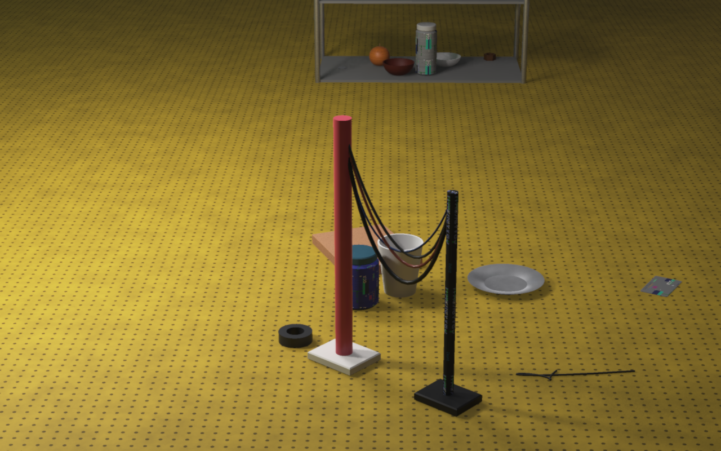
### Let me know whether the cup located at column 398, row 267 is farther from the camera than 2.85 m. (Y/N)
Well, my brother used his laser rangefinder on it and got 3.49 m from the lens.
Y.

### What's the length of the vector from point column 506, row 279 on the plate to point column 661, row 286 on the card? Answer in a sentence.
Between point column 506, row 279 on the plate and point column 661, row 286 on the card, the distance is 0.39 m.

